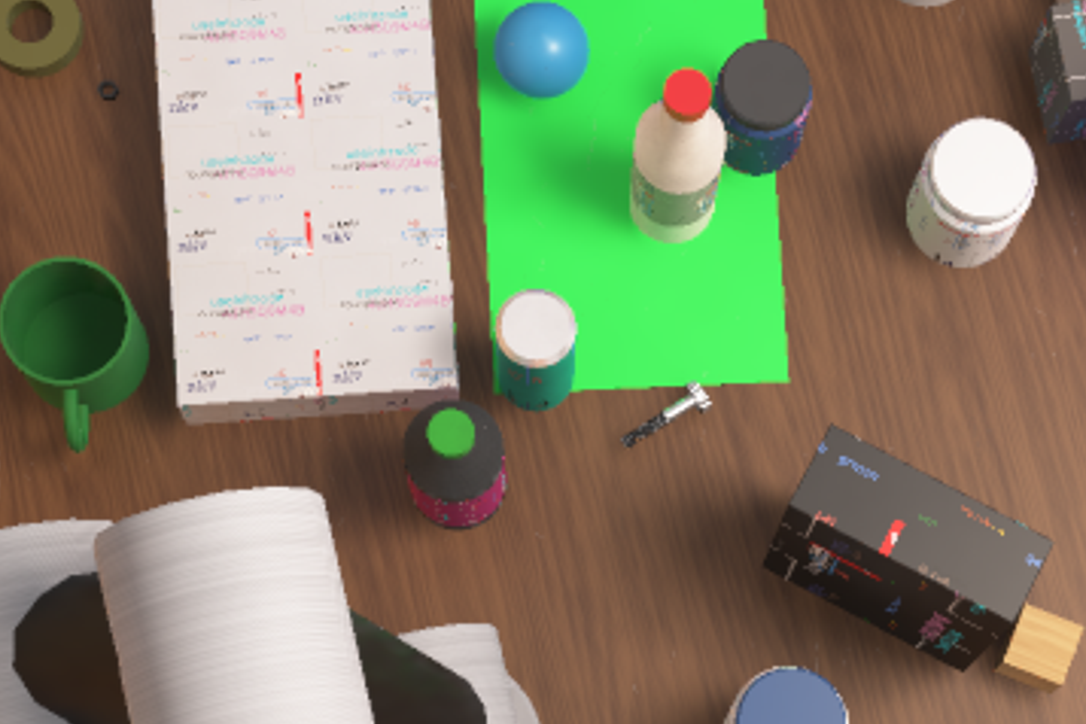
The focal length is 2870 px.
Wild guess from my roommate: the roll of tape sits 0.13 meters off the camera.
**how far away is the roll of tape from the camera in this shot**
The z-distance from the camera to the roll of tape is 1.99 meters.

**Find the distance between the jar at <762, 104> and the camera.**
The scene depth at the jar at <762, 104> is 1.94 meters.

